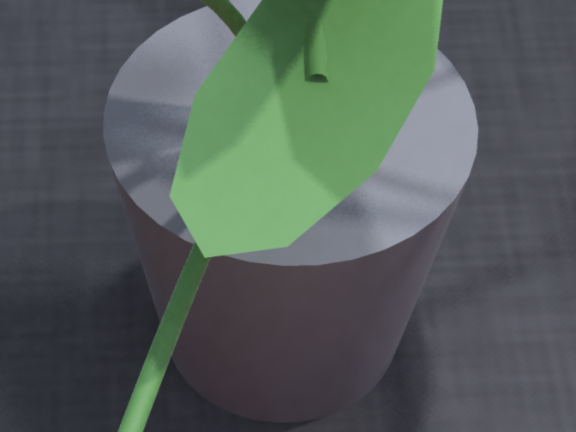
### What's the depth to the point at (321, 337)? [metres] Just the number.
0.443

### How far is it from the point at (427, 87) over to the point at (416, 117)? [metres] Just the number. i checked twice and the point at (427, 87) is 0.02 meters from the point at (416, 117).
0.02

